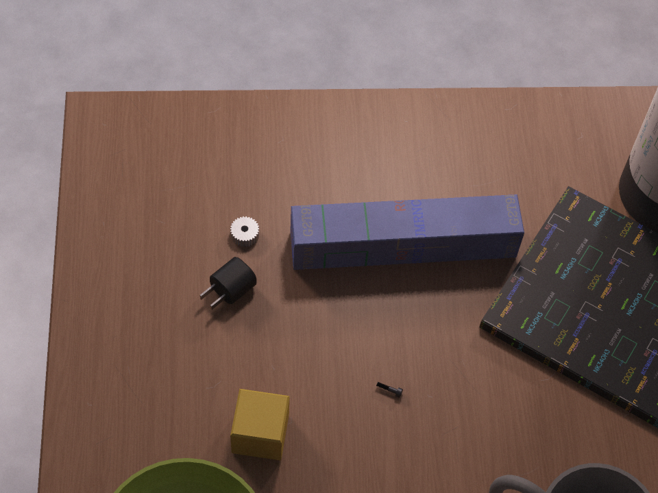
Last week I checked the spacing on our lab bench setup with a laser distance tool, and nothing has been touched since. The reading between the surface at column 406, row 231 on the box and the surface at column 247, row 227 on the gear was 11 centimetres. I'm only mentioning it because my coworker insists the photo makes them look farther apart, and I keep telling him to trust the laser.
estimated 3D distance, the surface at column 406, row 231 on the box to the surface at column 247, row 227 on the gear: 11 centimetres
